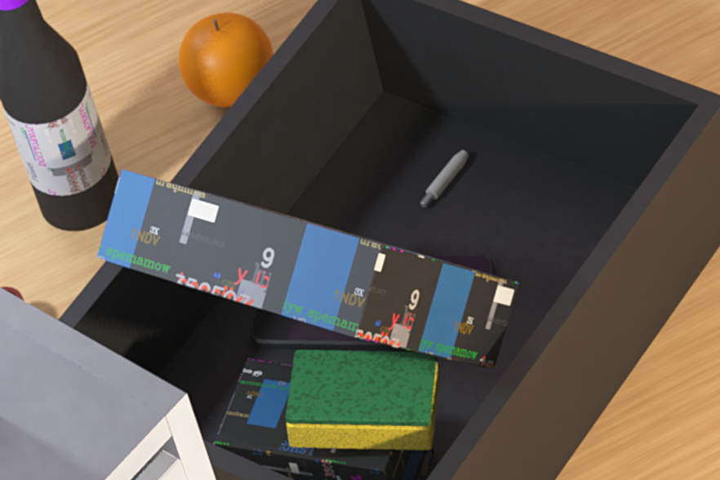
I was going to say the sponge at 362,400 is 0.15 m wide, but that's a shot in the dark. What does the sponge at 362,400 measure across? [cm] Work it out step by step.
Depth: about 239.7 cm
Opposite edges: (361, 447), (363, 351)
Apparent span = sqrt((363 - 361)^2 + (447 - 351)^2) = 96 px
Focal length: about 3790 px
Real span = depth * apparent span / focal length = 239.7 * 96 / 3790 = 6.1 cm
